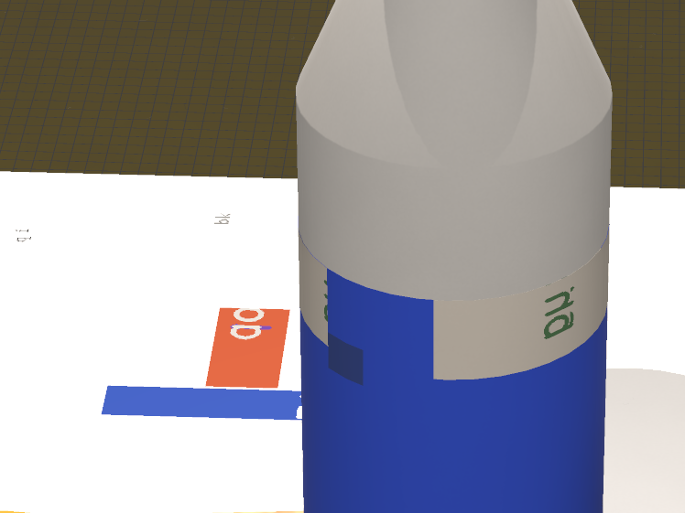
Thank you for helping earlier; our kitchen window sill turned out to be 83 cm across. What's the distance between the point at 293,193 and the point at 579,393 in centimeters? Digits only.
33
